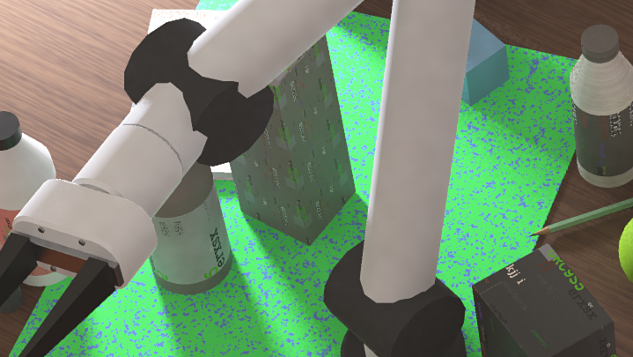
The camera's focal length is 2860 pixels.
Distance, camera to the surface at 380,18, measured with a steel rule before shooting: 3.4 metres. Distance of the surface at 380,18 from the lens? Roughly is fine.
3.4 metres
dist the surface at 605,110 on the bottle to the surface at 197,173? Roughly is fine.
0.4 metres
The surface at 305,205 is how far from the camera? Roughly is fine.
3.2 metres
